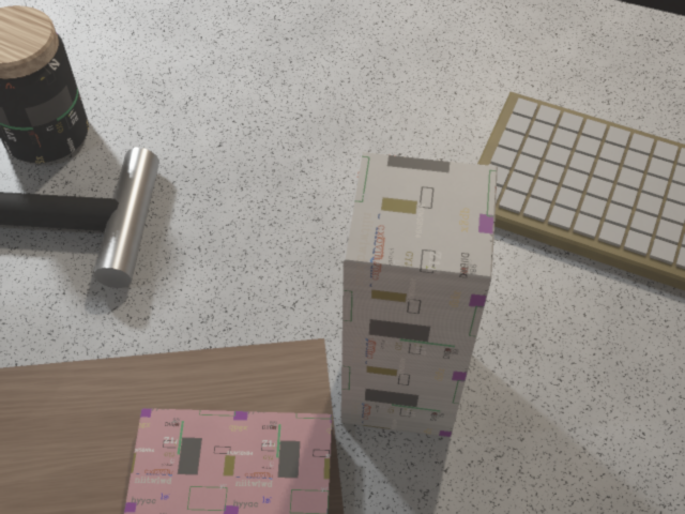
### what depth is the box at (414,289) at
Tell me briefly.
That's 18.2in.

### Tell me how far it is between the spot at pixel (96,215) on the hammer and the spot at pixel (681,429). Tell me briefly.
Looks like 17in.

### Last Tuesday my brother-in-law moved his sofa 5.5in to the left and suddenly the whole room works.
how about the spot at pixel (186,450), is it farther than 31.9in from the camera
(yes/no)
No.

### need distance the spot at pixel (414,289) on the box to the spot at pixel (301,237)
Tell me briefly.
Roughly 9.5in.

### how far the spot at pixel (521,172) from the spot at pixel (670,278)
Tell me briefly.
Around 5.3in, point to point.

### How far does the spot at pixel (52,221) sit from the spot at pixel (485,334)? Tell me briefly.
Looks like 12.8in.

